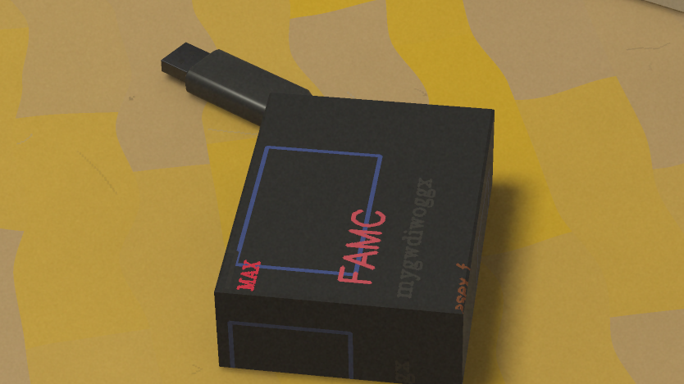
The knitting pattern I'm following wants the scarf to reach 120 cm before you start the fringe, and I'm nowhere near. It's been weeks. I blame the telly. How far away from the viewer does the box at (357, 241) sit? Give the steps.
Physical size ~ 6.8 cm
Endpoints: (232, 226), (481, 249)
Apparent size = sqrt((481 - 232)**2 + (249 - 226)**2) = 250 px
Focal length ~ 2310 px
Distance from the camera = focal length * physical size / apparent size = 2310 * 6.8 / 250 = 62.8 cm
